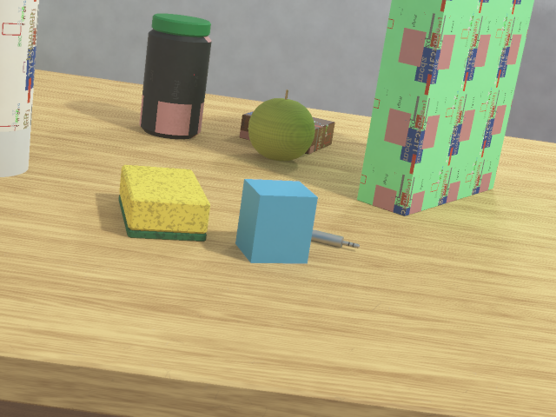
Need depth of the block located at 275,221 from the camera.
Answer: Approximately 66.9 cm.
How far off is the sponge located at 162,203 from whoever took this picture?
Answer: 68.4 cm.
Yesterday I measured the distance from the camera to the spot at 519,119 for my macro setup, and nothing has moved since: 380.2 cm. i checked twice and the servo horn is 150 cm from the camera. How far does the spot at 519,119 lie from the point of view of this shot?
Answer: That's given as 380.2 cm.
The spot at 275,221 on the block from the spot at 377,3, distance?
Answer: 326.6 cm
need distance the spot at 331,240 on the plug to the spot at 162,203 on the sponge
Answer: Straight line: 13.7 cm.
